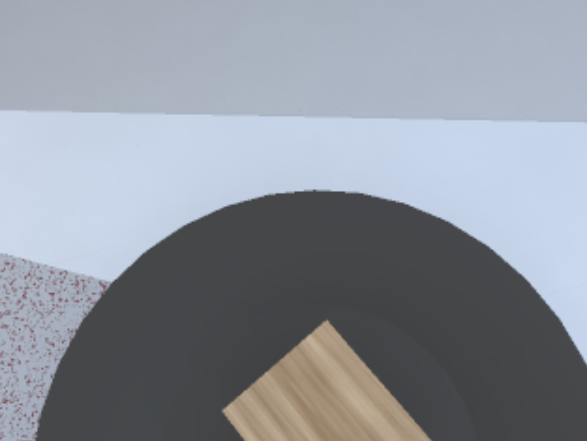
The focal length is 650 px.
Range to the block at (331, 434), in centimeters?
around 25.5 cm

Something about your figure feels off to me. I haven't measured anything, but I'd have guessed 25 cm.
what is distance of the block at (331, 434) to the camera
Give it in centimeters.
around 25.5 cm

